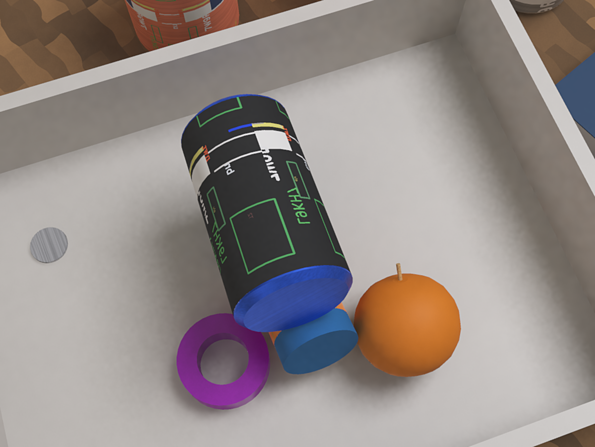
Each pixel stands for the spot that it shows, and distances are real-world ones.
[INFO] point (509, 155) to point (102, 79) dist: 28 cm
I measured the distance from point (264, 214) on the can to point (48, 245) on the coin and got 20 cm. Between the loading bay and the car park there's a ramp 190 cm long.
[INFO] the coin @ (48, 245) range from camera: 53 cm
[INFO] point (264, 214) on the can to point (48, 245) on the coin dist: 20 cm
